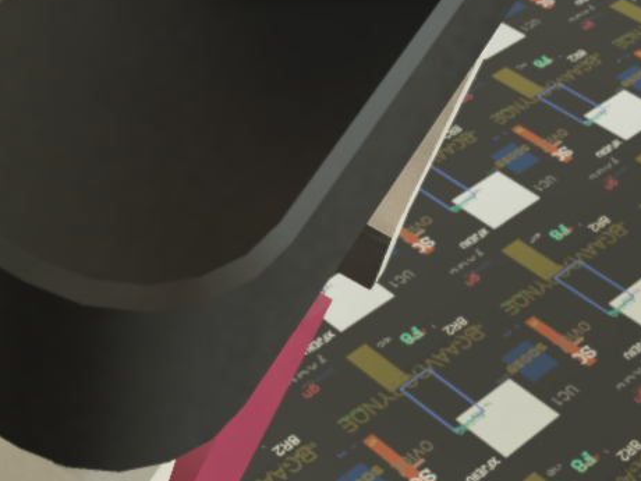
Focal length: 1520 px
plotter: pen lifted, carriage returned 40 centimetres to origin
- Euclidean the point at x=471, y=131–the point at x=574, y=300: 35.7 centimetres
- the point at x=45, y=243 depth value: 14.2 centimetres
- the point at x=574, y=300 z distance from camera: 186.6 centimetres
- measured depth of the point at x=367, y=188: 17.8 centimetres
